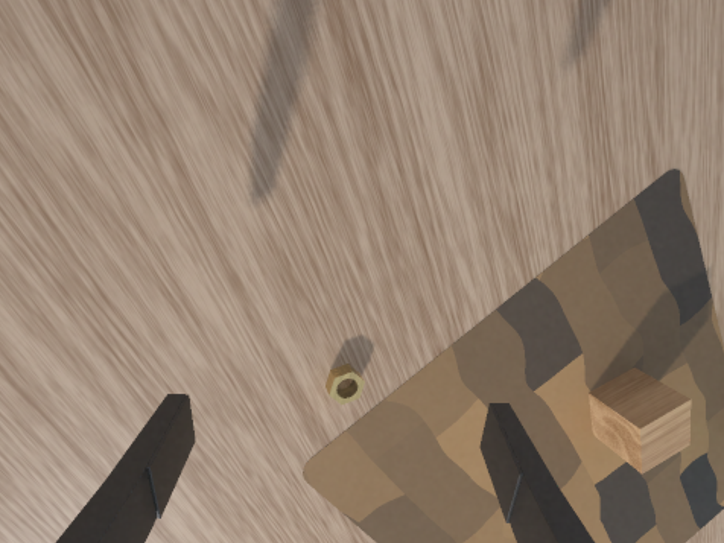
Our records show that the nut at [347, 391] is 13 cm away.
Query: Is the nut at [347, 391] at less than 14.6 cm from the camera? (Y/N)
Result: Y
